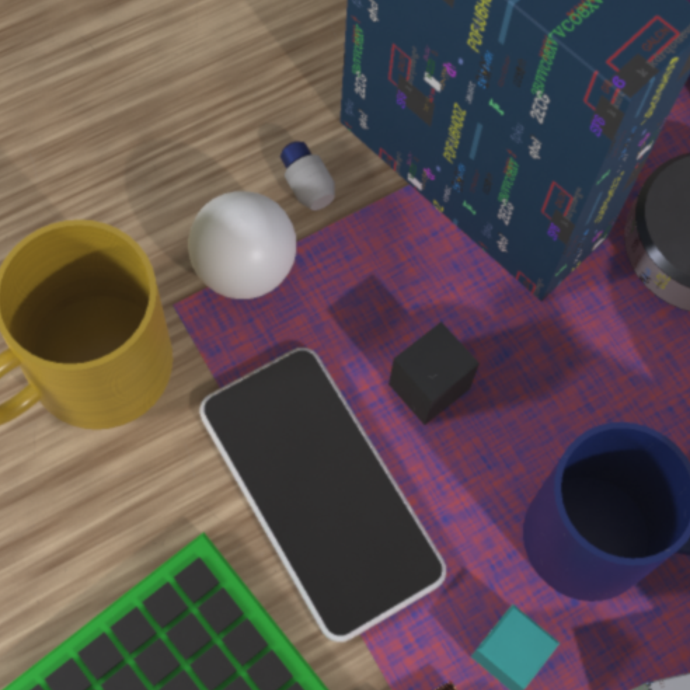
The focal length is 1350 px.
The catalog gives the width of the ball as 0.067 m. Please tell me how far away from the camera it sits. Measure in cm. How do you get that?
Physical size = 6.7 cm (given)
Edges: (188, 244), (295, 244)
Apparent size = 295 − 188 = 107 px
Depth = focal length × physical size ÷ apparent size = 1350 × 6.7 ÷ 107 = 84.5 cm
